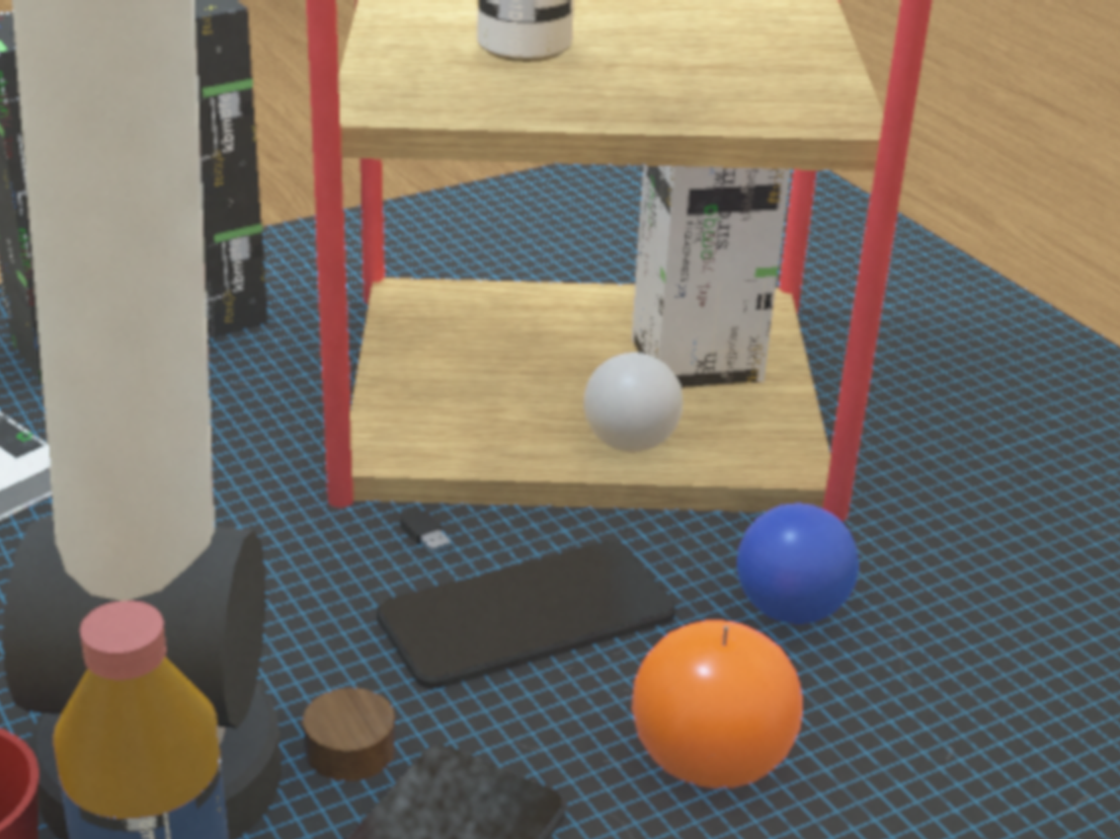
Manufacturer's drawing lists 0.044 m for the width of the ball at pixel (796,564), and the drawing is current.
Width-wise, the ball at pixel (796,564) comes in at 0.044 m.
